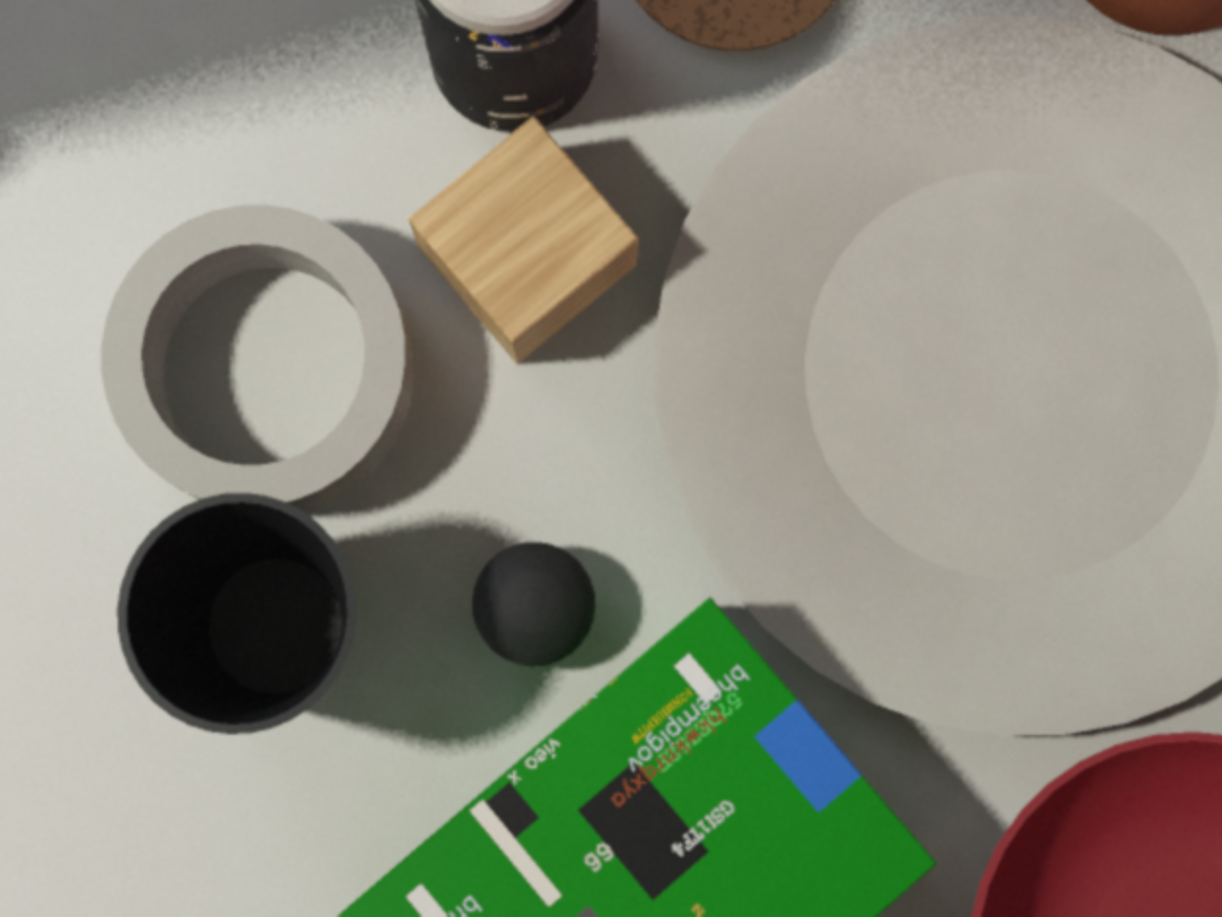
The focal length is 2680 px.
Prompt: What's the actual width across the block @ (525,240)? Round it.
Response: 6 centimetres

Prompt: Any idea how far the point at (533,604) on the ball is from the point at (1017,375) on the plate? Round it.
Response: I get 19 centimetres.

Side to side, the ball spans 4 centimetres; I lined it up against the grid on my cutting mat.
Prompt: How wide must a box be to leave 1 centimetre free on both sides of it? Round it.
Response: That comes to 6 centimetres.

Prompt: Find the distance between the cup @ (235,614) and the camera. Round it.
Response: That's 91 centimetres.

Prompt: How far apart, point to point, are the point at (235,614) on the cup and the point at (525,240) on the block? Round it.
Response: 16 centimetres

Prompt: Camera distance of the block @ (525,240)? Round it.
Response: 88 centimetres.

